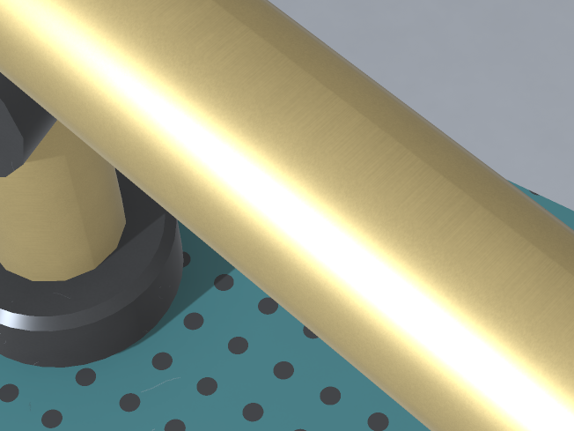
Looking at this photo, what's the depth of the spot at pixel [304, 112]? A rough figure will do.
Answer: roughly 14 inches
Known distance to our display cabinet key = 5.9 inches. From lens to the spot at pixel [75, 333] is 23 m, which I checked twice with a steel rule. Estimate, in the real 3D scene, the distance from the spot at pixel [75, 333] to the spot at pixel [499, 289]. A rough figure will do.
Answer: roughly 12 inches
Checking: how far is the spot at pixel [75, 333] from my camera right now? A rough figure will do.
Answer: 23 m can't be right. It looks like about 23 inches.
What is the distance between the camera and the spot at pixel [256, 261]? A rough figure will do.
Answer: roughly 14 inches
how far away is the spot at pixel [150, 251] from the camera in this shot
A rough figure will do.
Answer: roughly 24 inches
